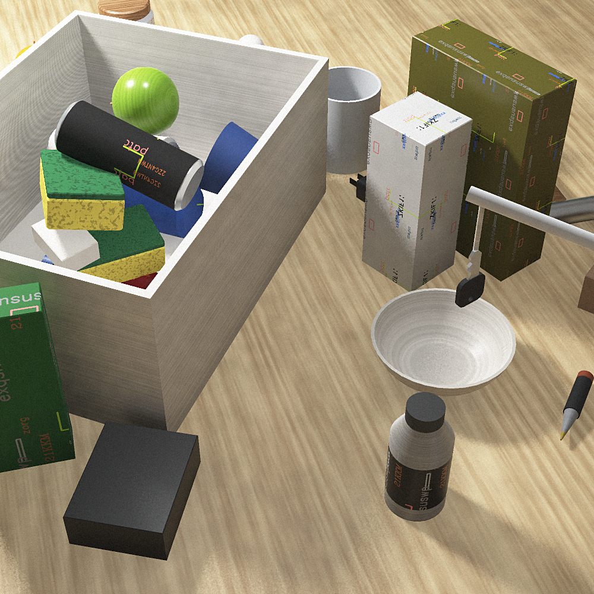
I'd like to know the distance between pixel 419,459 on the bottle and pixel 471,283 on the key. approx 0.25 m
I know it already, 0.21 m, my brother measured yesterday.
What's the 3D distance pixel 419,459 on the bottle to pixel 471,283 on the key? 0.21 m
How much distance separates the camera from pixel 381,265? It's 0.87 m away.
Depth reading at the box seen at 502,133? Depth: 0.79 m.
